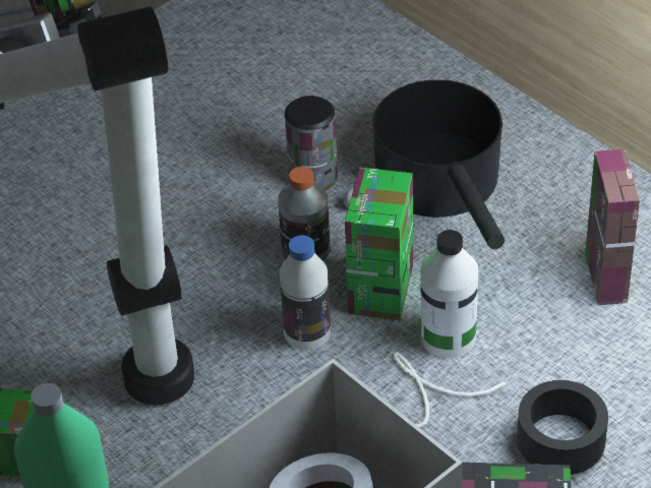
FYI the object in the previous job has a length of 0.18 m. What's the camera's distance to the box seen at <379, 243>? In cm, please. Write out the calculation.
Physical size ≈ 18.9 cm
Edge pixels: (378, 170), (378, 317)
Size in pixels = 317 - 170 = 147 px
Focal length ≈ 1840 px
Distance = focal length · physical size / size in pixels = 1840 · 18.9 / 147 = 236.6 cm
